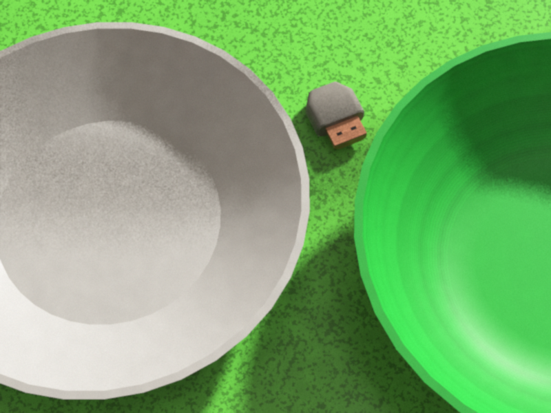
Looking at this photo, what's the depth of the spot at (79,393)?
Around 37.4 cm.
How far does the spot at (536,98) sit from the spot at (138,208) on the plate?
Around 16.1 cm.
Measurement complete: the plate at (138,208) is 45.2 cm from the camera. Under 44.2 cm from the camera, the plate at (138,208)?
Nope.
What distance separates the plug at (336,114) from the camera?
Around 46.4 cm.
